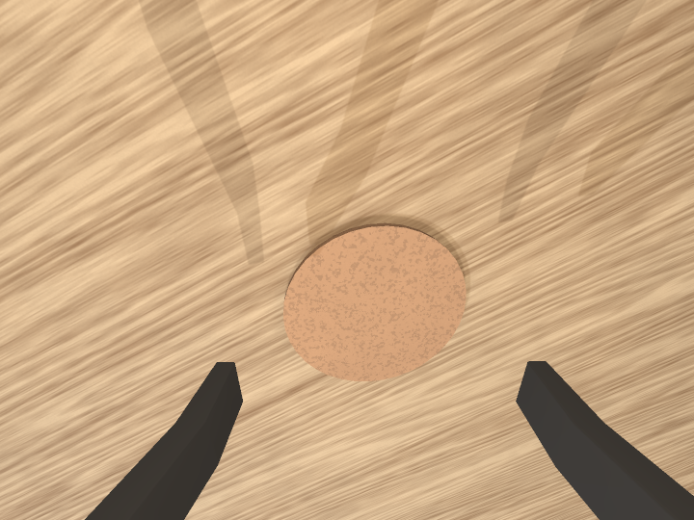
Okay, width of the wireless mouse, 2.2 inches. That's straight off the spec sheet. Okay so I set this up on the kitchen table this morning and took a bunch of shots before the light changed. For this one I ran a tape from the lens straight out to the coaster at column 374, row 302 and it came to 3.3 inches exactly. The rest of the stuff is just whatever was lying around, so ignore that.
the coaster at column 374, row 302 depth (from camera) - 3.3 inches
